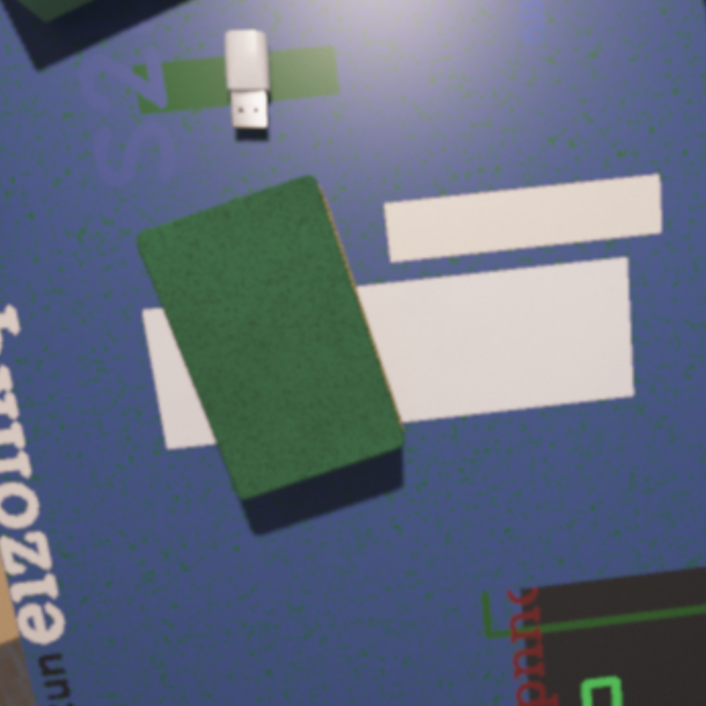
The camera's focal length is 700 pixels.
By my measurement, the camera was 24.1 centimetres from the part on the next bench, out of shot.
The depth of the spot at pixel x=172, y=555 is 28.1 centimetres.
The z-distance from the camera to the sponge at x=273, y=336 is 23.6 centimetres.
